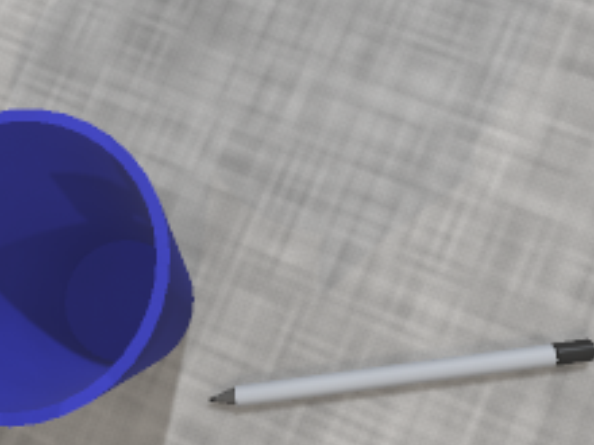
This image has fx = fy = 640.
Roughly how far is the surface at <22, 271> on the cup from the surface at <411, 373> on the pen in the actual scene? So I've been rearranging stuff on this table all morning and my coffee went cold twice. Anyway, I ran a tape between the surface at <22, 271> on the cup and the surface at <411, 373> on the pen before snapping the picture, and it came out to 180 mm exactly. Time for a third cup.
180 mm
